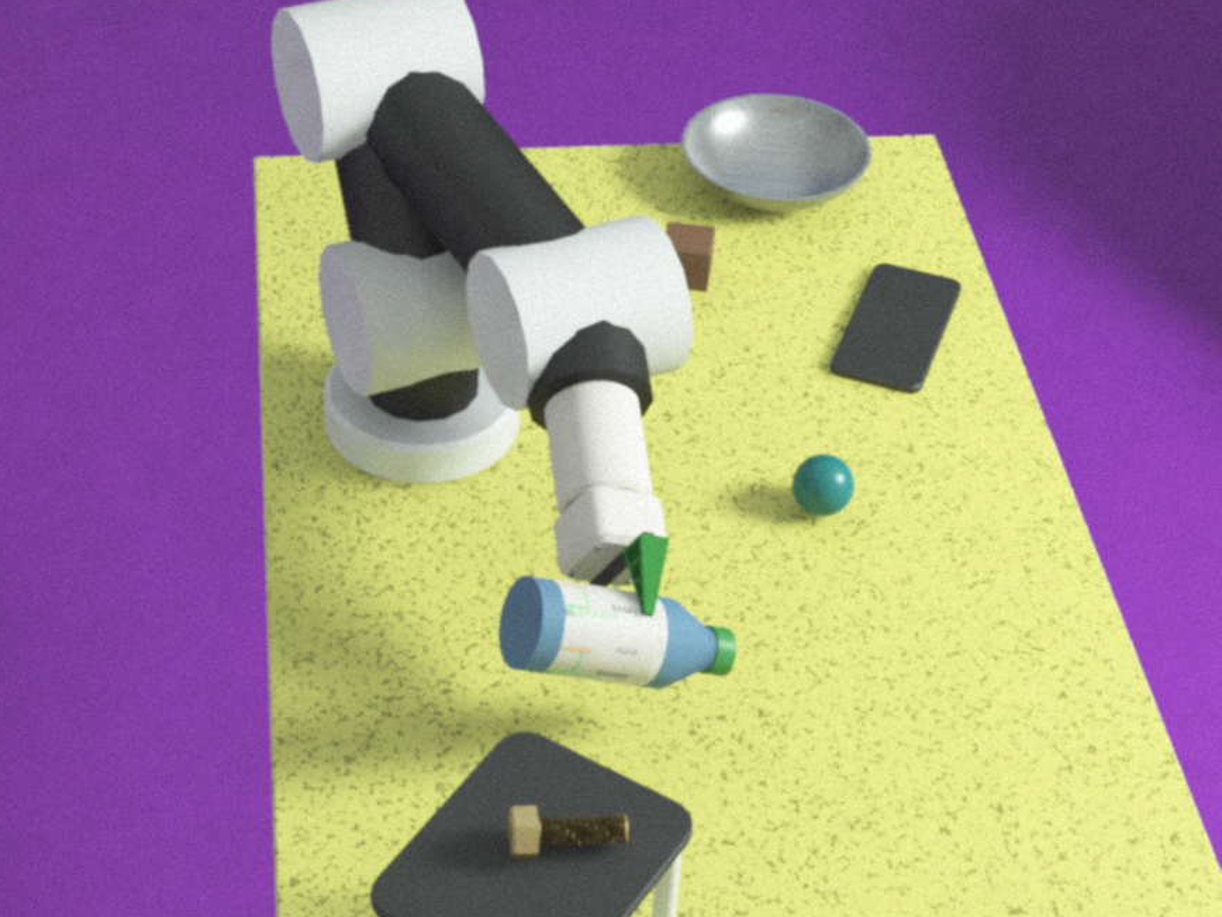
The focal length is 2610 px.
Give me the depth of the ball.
around 1.76 m
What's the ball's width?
around 0.04 m
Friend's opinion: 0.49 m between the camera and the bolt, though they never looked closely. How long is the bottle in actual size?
around 0.15 m
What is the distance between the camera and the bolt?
around 1.37 m
